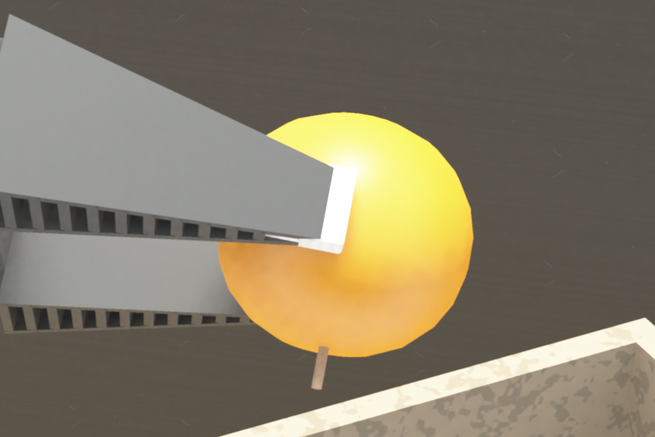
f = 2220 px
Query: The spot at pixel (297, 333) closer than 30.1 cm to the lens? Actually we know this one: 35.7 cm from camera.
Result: no
